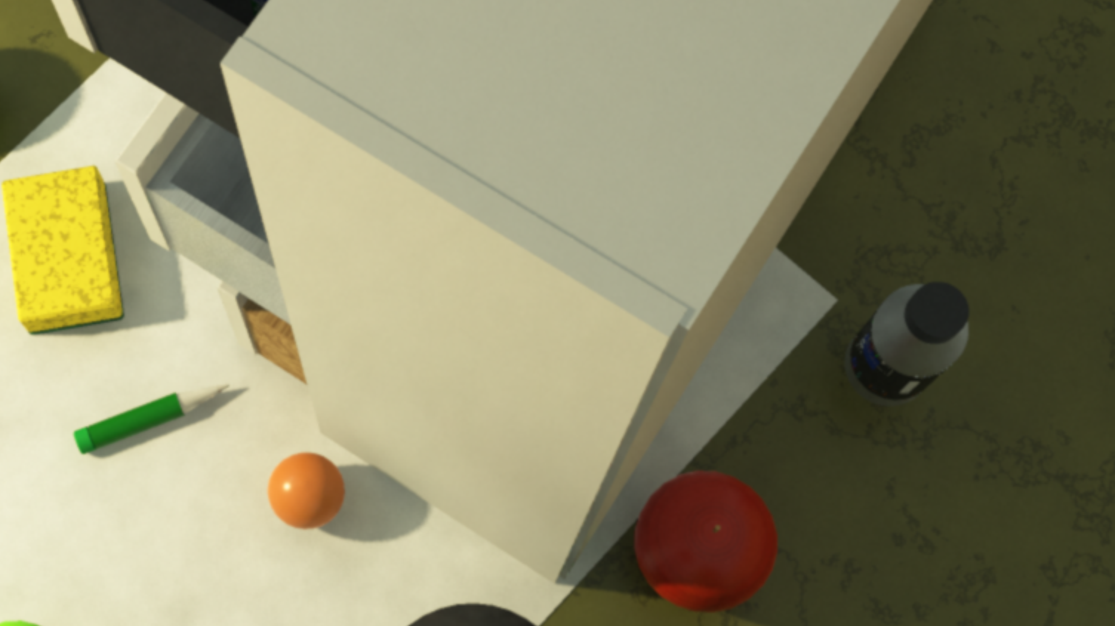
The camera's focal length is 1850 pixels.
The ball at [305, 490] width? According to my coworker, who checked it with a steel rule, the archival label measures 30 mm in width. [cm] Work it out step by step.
Depth ≈ 101.0 cm
Edges: (273, 507), (339, 474)
Size in pixels = √((339 − 273)² + (507 − 474)²) = 74 px
Real size = depth × size in pixels / focal length = 101.0 × 74 / 1850 = 4.0 cm
